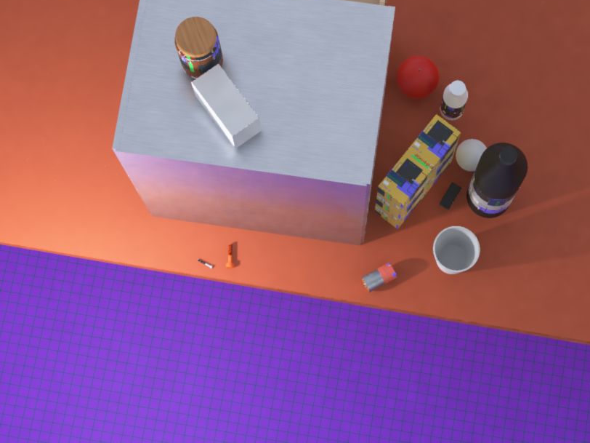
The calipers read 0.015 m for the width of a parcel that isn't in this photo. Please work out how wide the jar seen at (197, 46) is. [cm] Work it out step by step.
Depth ≈ 211.8 cm
Opposite edges: (178, 52), (218, 39)
Apparent size = √((218 − 178)² + (52 − 39)²) = 42 px
Focal length ≈ 1370 px
Physical size = depth × apparent size / focal length = 211.8 × 42 / 1370 = 6.5 cm
